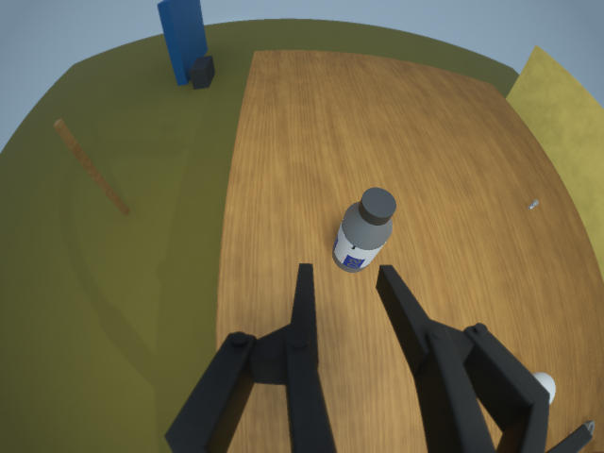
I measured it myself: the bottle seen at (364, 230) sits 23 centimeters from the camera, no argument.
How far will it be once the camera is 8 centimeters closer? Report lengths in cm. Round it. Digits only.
15
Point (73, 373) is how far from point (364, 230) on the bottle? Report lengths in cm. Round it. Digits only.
175
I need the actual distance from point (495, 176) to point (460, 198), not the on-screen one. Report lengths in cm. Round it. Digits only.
14
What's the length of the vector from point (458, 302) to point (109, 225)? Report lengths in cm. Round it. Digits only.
184
